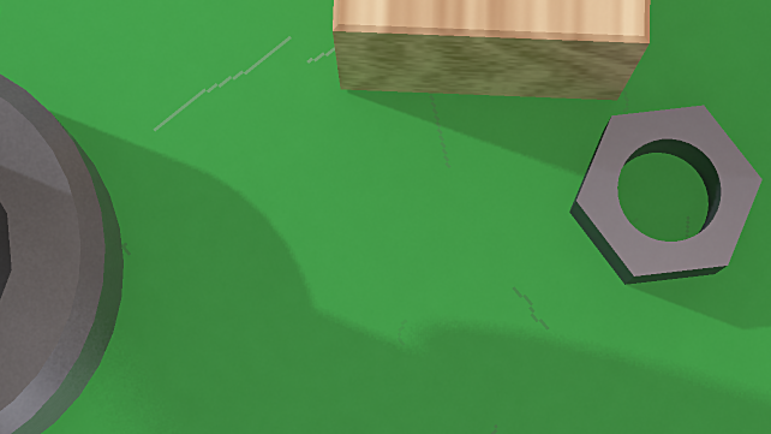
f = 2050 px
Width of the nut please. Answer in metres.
0.032 m
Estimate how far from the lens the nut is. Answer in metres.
0.407 m
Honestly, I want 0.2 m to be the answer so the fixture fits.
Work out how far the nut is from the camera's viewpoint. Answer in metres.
0.407 m
